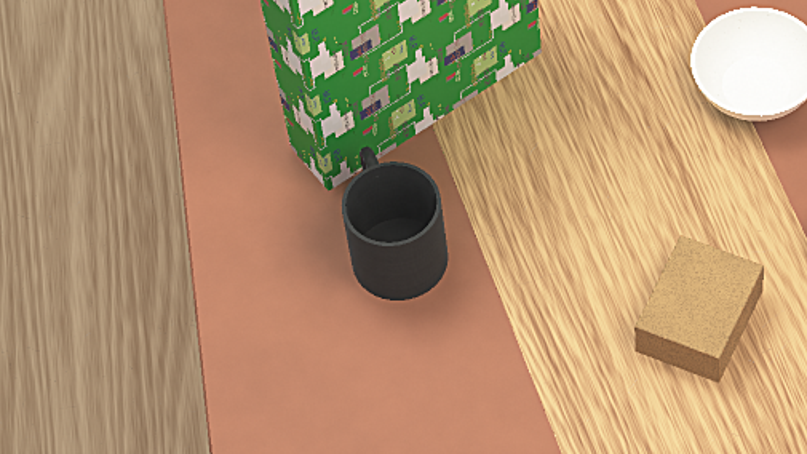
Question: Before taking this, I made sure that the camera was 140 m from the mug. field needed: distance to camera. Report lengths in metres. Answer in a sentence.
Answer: That 140 m doesn't fit this picture. I'd estimate 2.31 m.

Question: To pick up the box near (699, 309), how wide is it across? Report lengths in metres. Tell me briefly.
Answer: The box near (699, 309): about 0.07 m.

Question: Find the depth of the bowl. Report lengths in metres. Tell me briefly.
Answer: 2.39 m, roughly.

